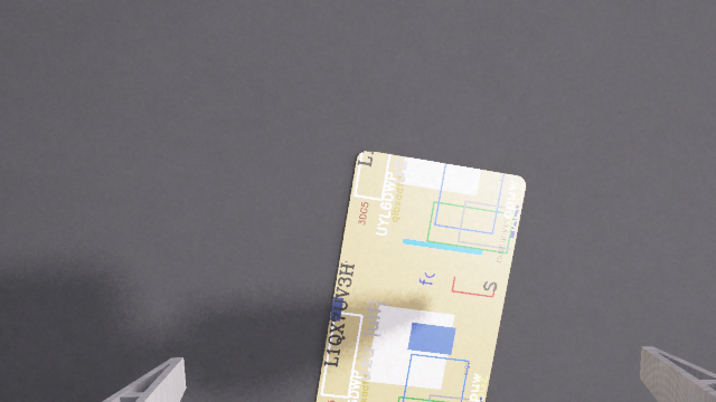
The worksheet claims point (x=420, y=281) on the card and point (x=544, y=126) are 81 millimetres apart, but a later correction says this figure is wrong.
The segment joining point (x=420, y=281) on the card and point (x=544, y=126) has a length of 62 millimetres.
